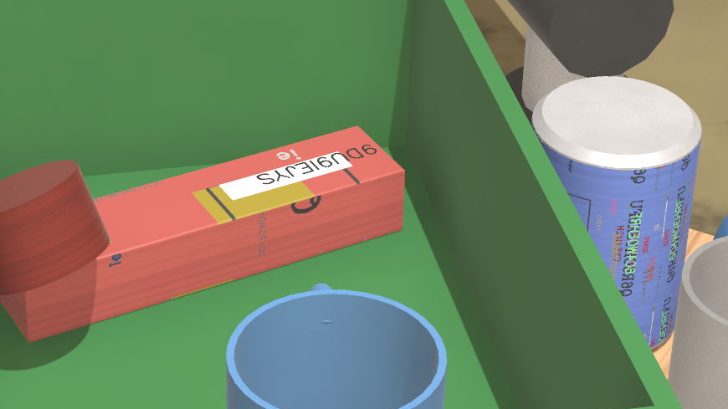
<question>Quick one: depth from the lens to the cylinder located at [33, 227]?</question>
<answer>911 millimeters</answer>
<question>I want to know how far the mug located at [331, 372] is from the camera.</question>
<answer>885 millimeters</answer>
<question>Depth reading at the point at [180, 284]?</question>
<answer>1004 millimeters</answer>
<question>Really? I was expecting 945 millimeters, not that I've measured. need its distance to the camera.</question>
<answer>1004 millimeters</answer>
